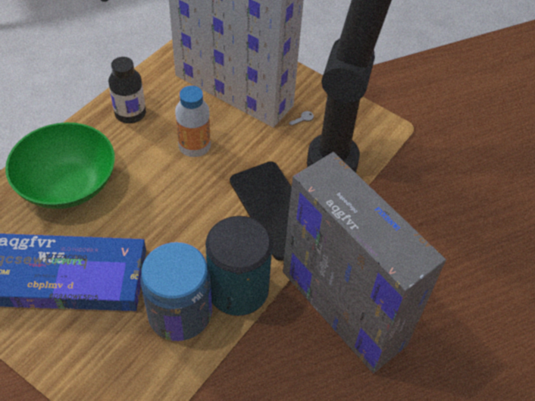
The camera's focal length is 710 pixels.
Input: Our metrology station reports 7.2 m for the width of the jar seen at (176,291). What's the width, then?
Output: That 7.2 m doesn't fit this picture. I'd estimate 7.2 cm.
